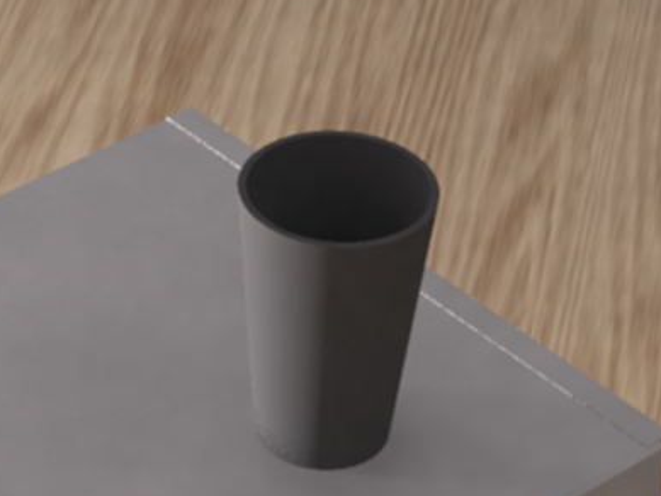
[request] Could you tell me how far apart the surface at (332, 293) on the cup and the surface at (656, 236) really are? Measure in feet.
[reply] Approximately 3.9 ft
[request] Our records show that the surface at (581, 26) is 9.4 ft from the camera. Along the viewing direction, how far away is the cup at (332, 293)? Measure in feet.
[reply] Approximately 4.4 ft
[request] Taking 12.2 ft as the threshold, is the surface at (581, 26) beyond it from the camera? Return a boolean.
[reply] False
